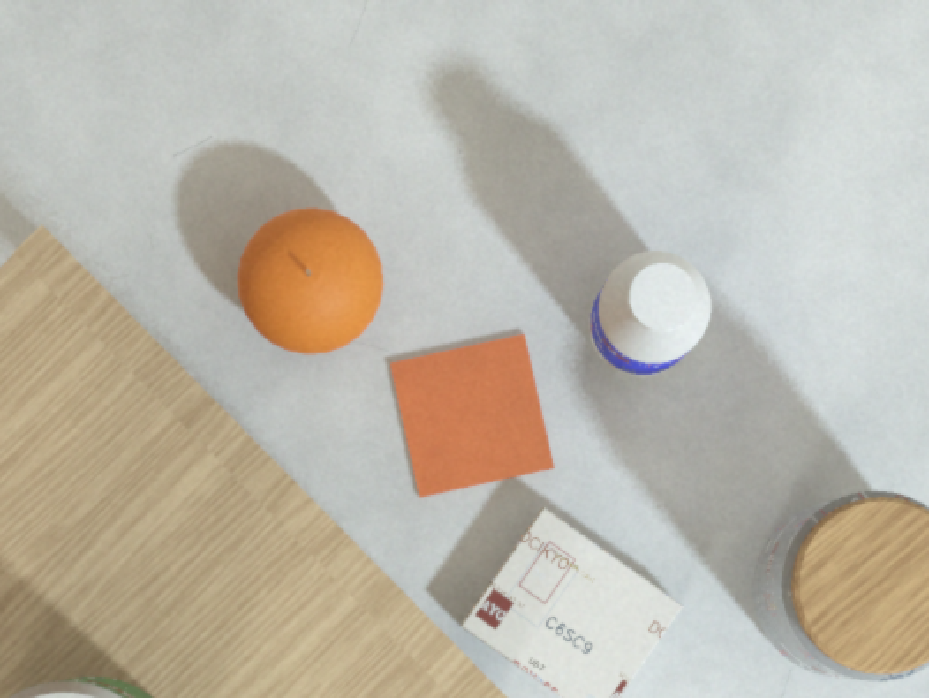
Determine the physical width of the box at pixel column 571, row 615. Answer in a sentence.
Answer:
It's about 0.08 metres across.
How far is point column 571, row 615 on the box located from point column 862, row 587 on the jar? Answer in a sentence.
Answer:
That's roughly 0.17 metres.
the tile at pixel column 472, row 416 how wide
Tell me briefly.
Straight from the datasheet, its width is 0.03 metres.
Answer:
0.03 metres
